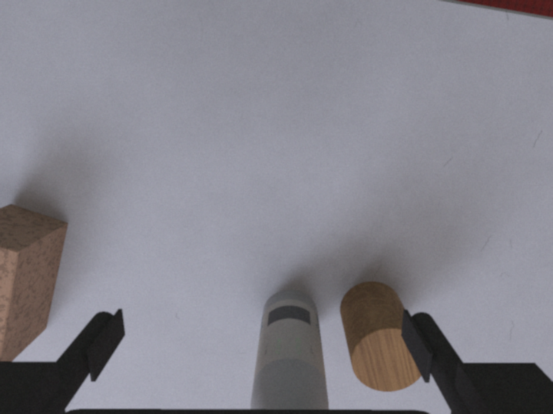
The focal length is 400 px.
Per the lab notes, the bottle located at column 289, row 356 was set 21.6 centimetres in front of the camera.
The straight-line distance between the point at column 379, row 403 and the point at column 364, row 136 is 21.2 centimetres.
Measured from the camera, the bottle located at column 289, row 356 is 21.6 centimetres away.
